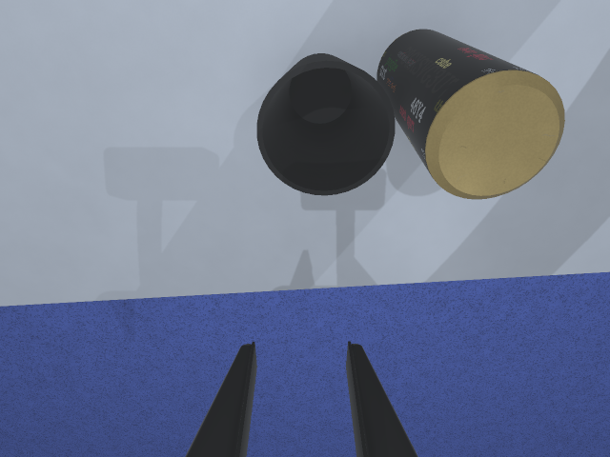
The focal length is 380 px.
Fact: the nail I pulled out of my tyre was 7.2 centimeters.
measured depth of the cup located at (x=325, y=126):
27 centimeters
